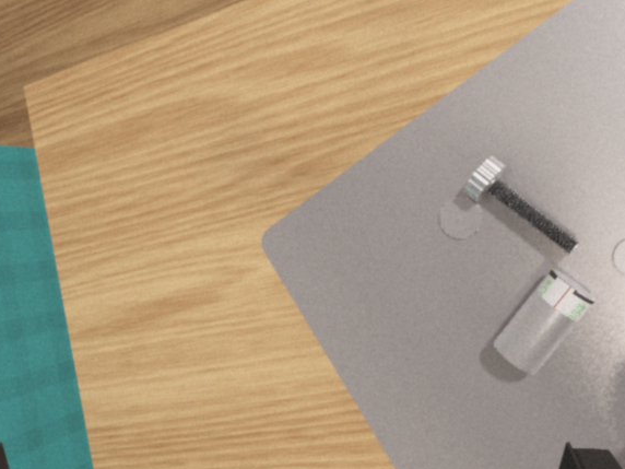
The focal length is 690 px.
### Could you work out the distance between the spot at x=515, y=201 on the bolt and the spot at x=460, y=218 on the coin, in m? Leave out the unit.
0.035

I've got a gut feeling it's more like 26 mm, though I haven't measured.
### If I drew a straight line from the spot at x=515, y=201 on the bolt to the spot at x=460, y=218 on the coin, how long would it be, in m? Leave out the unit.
0.035

